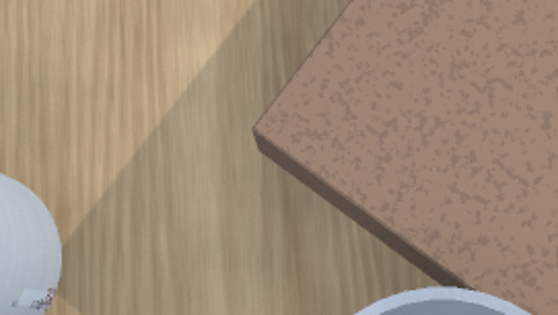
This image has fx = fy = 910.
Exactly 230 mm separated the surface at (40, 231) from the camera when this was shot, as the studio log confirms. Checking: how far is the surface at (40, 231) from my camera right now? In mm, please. 230
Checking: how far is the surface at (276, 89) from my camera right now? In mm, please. 256
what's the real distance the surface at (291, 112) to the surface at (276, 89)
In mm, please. 34
